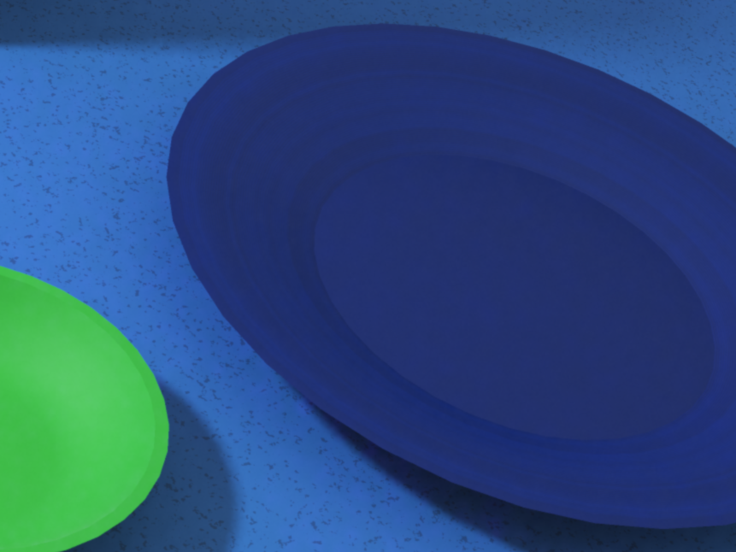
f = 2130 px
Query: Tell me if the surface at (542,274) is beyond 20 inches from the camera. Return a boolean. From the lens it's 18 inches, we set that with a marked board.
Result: False
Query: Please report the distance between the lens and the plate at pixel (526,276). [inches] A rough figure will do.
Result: 18
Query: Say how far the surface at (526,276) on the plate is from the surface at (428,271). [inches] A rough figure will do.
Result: 1
